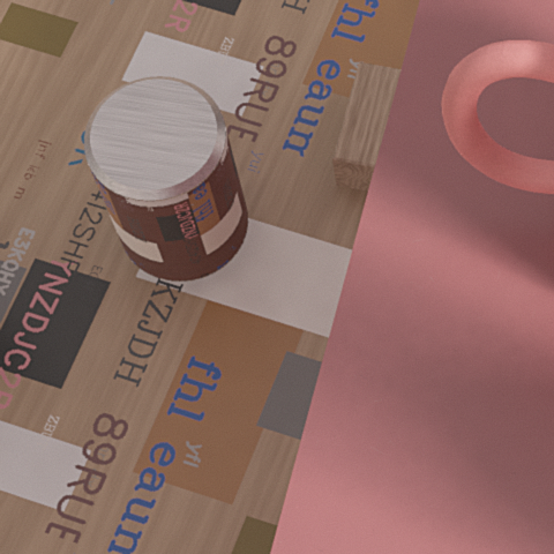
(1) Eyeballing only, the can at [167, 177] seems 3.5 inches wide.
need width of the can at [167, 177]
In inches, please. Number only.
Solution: 2.8
